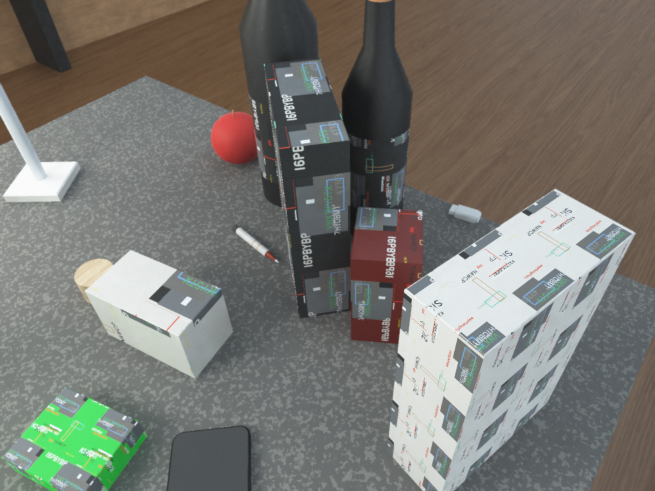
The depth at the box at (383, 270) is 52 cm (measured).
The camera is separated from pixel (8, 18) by 293.1 cm.
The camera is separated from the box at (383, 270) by 52 cm.
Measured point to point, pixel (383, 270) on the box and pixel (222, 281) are 25.5 cm apart.
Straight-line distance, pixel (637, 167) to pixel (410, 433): 219.9 cm.
